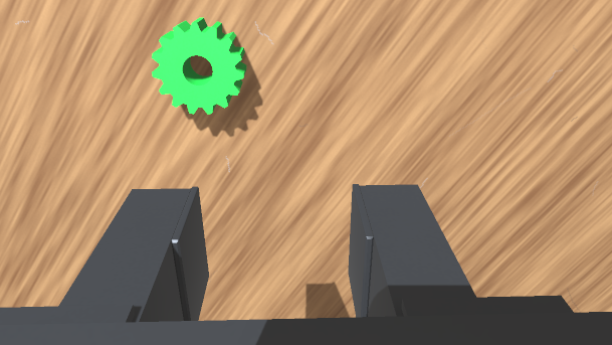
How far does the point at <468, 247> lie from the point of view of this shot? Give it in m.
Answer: 0.23
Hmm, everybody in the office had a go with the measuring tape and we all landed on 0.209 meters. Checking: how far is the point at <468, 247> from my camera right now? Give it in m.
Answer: 0.209
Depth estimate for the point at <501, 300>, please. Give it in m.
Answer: 0.059
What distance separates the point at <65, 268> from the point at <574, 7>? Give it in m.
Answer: 0.229
